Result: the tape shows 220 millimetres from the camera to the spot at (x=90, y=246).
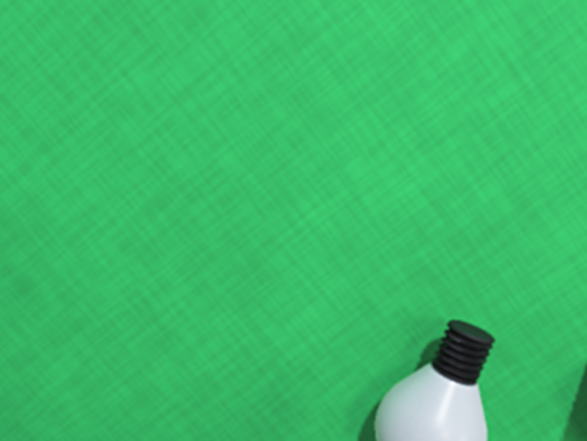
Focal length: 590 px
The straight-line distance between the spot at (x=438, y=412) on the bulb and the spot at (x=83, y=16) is 179 millimetres.
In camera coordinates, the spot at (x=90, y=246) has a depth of 220 millimetres.
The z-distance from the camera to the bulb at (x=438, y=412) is 190 millimetres.
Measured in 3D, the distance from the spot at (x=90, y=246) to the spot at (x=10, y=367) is 61 millimetres.
